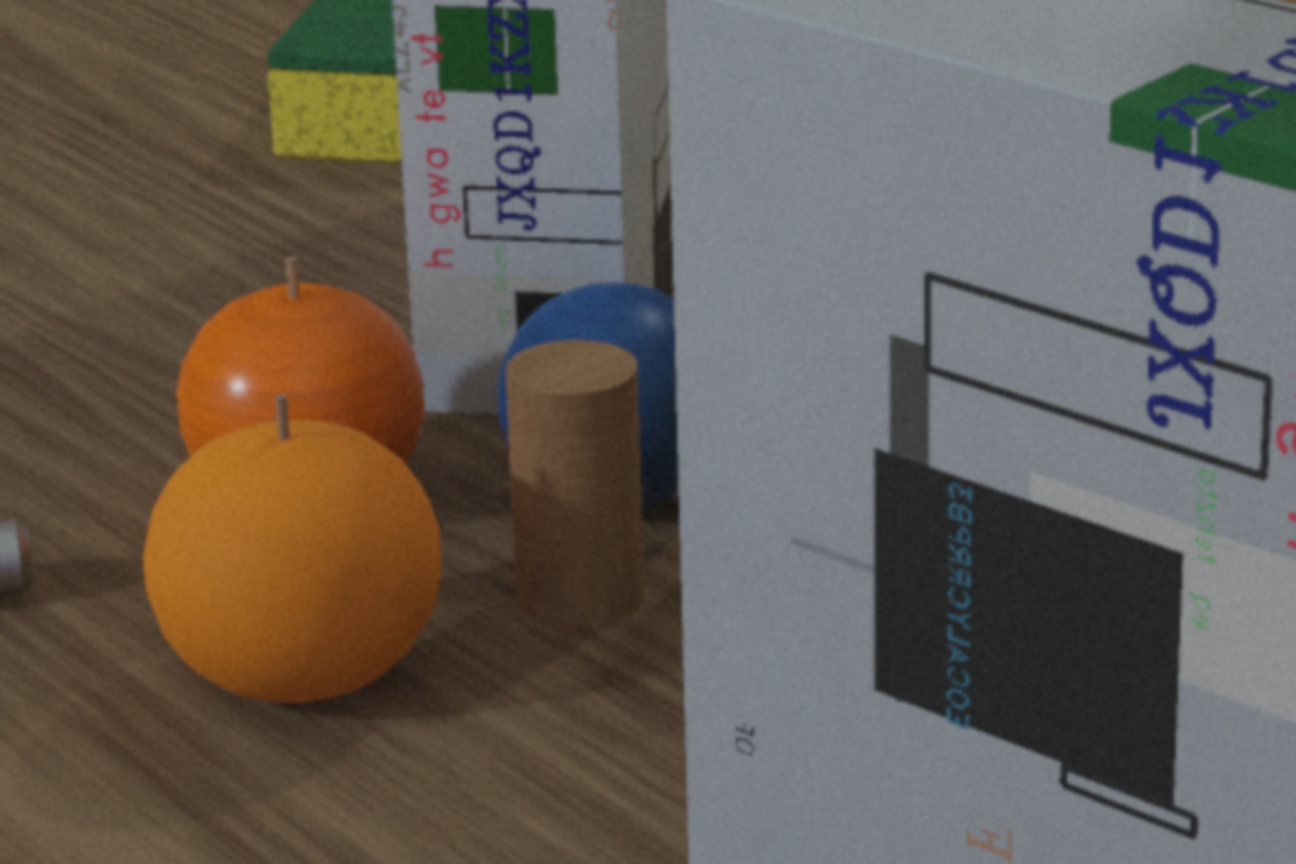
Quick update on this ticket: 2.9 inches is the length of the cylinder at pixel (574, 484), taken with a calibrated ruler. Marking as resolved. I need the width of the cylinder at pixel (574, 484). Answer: 1.3 inches
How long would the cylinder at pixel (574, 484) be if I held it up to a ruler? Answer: 2.9 inches
